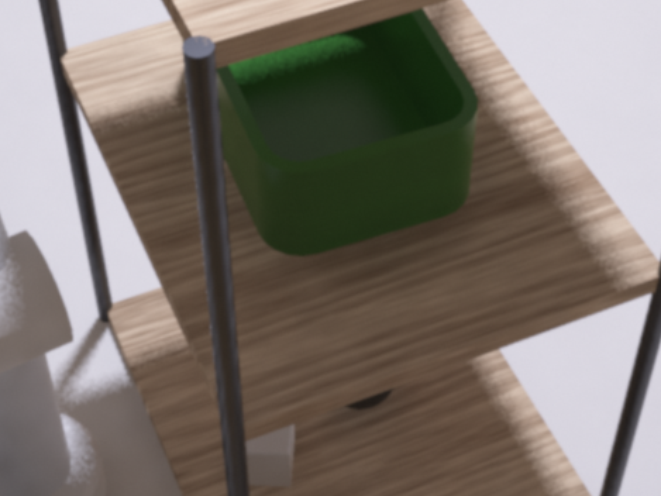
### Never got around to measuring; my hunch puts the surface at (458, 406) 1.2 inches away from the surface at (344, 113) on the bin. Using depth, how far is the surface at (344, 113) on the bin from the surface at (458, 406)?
10.2 inches

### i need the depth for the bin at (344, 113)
32.6 inches

